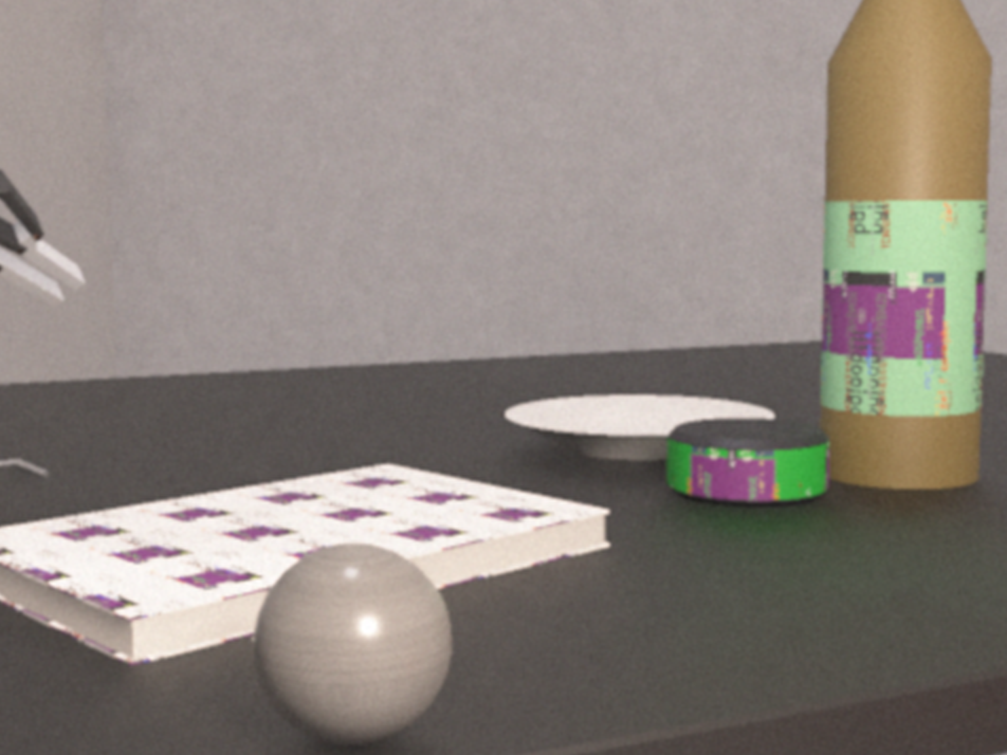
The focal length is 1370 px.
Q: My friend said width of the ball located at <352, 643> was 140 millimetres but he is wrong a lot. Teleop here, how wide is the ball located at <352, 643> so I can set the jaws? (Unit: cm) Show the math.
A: Distance: about 37.9 cm
Endpoints: (252, 642), (449, 642)
Apparent span = 449 - 252 = 197 px
True span = distance * apparent span / focal length = 37.9 * 197 / 1370 = 5.4 cm
